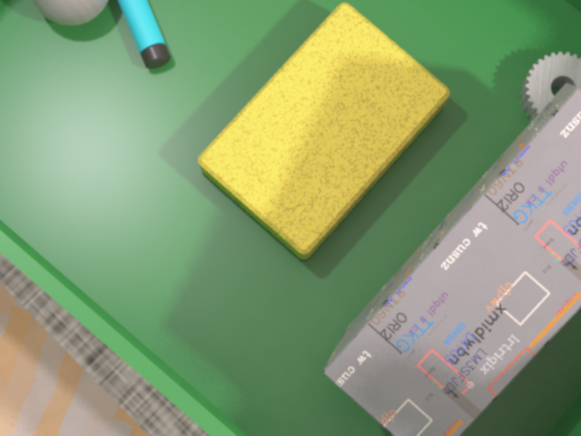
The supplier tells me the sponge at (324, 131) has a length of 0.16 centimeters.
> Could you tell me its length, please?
It looks closer to 11.6 centimeters, so I'd double-check that 0.16 centimeters.
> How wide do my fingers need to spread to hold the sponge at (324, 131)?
7.6 centimeters
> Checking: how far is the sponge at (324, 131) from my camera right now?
66 centimeters
